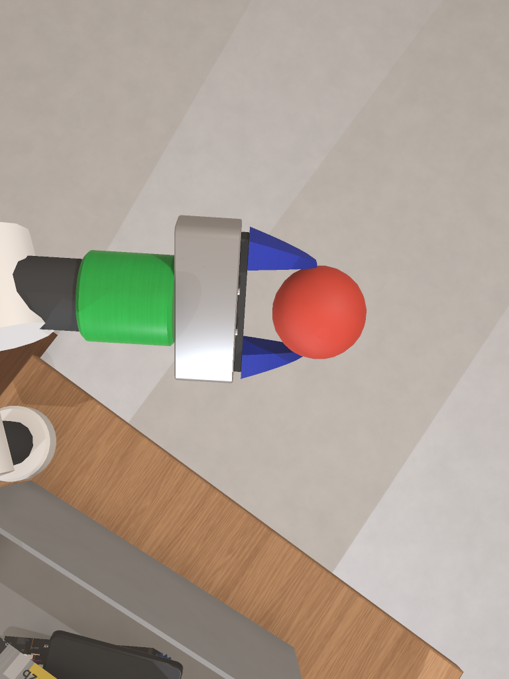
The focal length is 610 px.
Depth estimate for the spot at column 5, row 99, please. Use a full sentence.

In camera coordinates, the spot at column 5, row 99 has a depth of 163.1 cm.

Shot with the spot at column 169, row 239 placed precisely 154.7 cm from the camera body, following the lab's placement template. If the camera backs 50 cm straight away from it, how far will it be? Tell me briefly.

Going by the figure you gave, it's 204.7 cm.

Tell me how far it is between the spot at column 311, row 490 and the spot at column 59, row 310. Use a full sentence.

A string stretched from the spot at column 311, row 490 to the spot at column 59, row 310 would measure 113.1 cm.

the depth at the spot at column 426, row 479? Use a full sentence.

Seen from the camera, the spot at column 426, row 479 lies at a depth of 147.3 cm.

